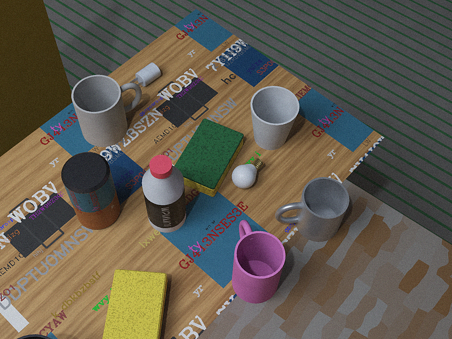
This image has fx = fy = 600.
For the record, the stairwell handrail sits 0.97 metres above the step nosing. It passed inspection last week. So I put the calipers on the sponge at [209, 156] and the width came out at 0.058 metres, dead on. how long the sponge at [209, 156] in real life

approximately 0.087 metres

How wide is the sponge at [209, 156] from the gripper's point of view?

0.058 metres

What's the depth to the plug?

approximately 0.775 metres

